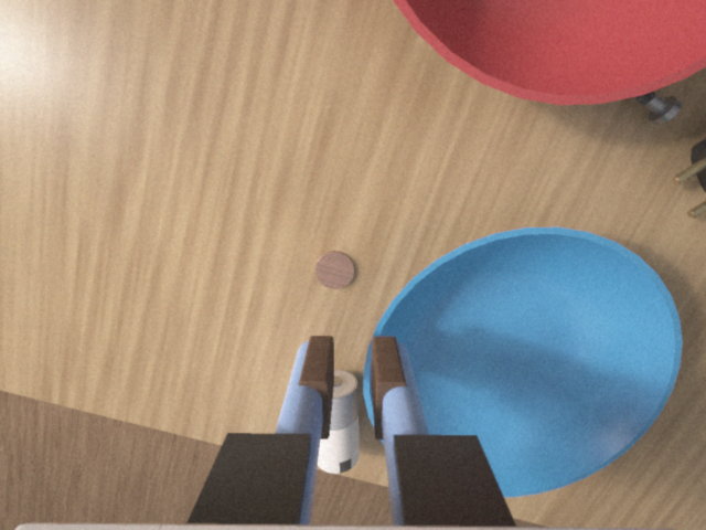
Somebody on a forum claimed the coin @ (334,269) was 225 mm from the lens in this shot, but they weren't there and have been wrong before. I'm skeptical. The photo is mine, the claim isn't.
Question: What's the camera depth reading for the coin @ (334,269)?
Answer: Looks like 188 mm.

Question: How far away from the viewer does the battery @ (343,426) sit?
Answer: About 191 mm from the camera.

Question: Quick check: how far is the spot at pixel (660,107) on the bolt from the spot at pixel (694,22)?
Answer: About 37 mm.

